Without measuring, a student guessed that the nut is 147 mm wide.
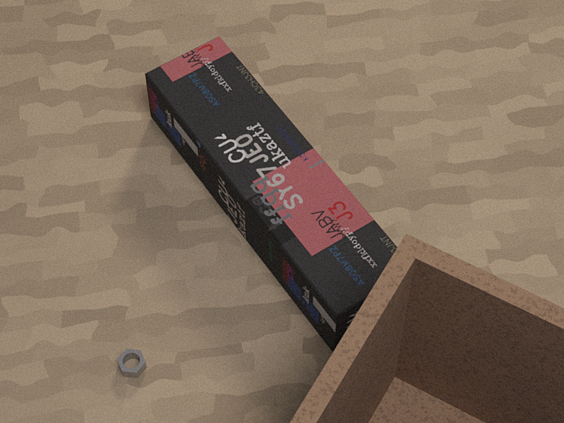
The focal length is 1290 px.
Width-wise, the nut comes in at 13 mm.
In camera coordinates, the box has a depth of 671 mm.
